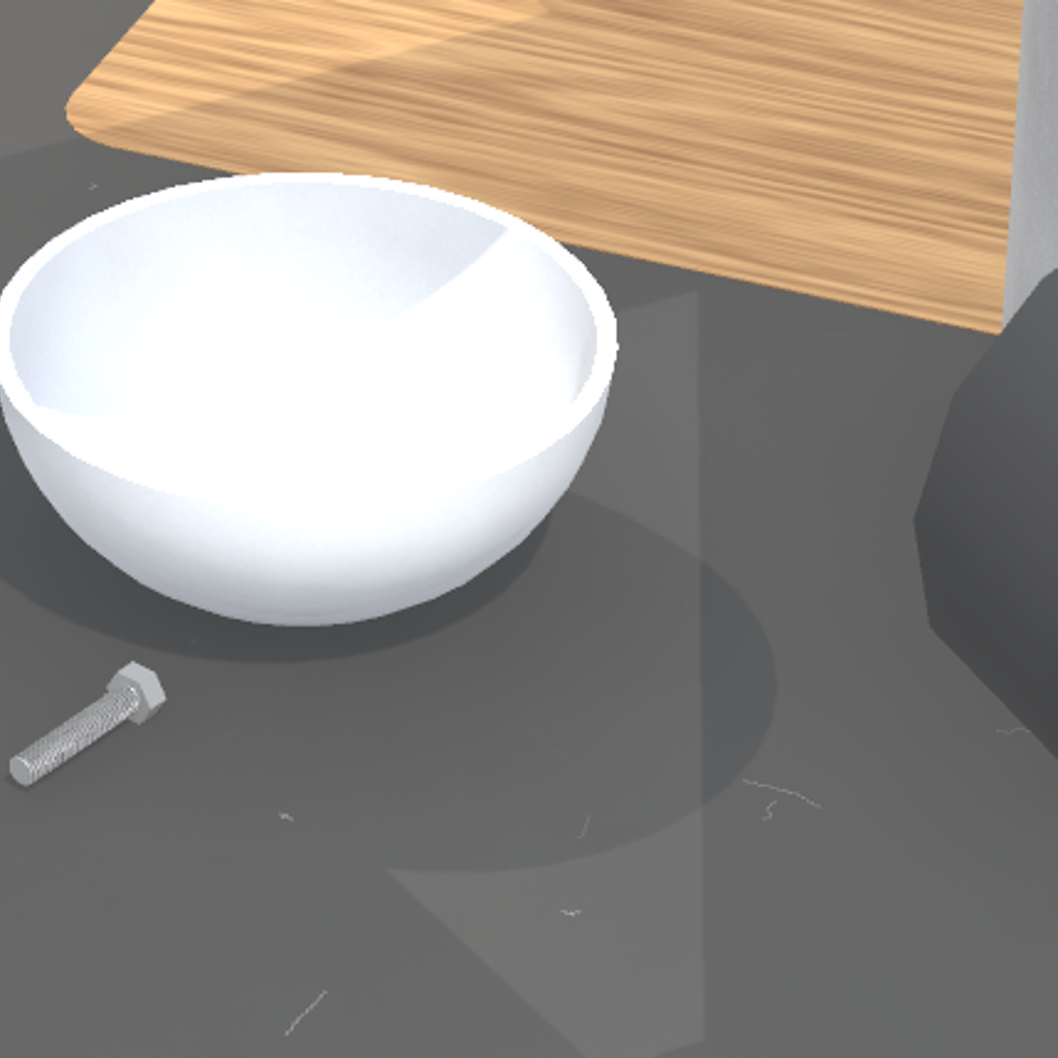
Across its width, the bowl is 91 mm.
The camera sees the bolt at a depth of 823 mm.
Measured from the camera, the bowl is 889 mm away.
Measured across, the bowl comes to 91 mm.
